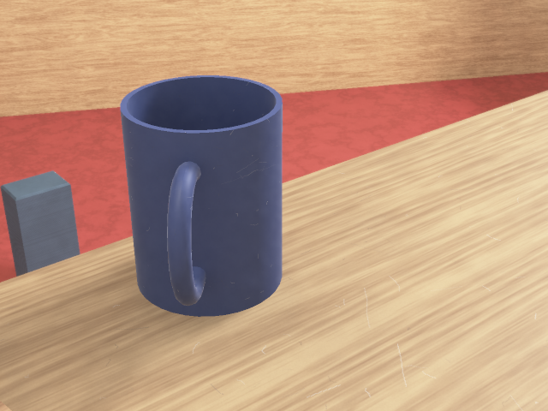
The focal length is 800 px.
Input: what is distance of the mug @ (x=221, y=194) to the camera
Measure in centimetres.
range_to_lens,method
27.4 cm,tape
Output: 27.4 cm
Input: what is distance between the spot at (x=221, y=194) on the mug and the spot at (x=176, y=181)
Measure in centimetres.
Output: 2.4 cm
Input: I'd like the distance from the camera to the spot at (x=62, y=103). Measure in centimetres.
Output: 206.4 cm
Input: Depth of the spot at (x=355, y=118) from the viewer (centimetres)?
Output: 202.7 cm
